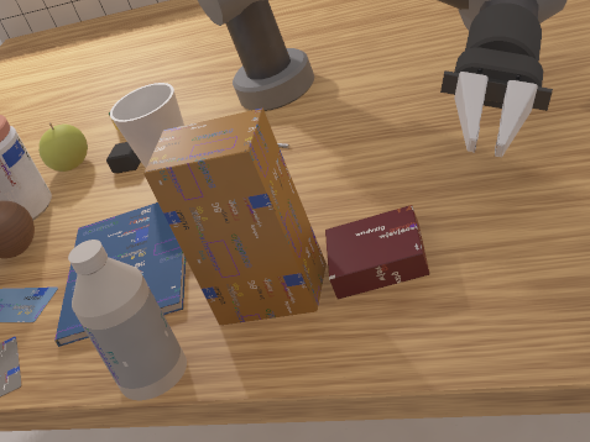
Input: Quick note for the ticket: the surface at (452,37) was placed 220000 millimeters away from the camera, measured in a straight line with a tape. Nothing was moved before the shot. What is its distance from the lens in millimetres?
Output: Roughly 1244 millimeters. The 220000 millimeters figure must have the wrong number or unit.
